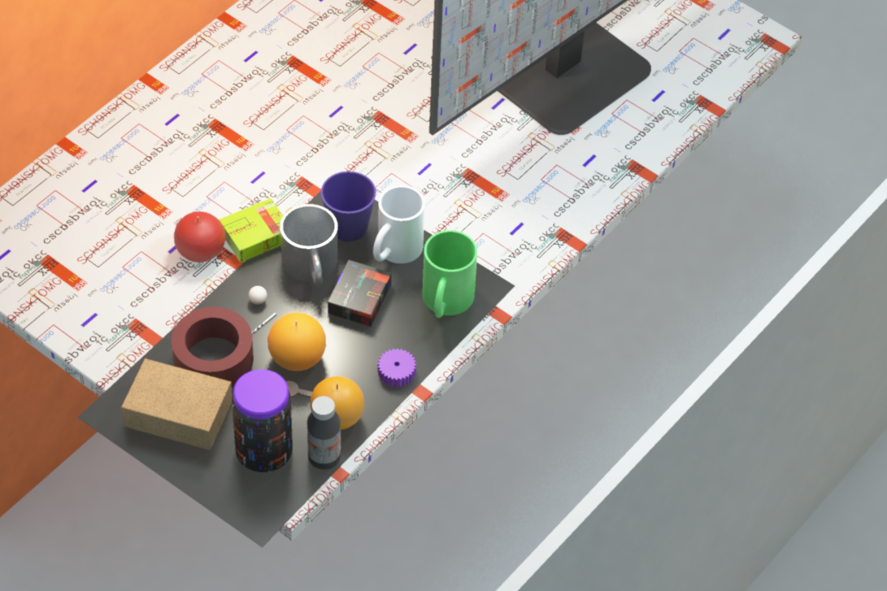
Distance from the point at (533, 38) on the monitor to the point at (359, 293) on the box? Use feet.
1.6 ft
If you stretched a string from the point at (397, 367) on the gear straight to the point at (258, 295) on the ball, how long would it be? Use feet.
0.8 ft
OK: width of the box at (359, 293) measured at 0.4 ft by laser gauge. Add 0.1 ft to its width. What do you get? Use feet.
0.5 ft
